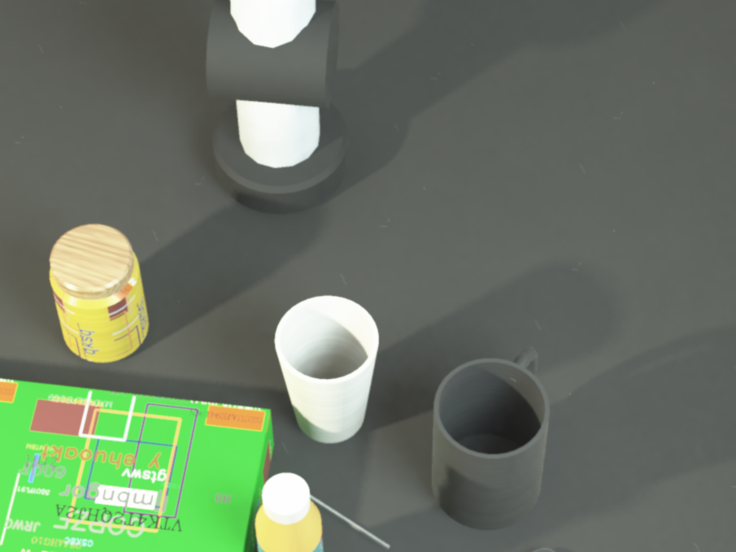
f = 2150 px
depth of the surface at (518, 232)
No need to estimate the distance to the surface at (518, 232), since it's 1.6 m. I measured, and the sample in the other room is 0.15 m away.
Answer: 1.6 m
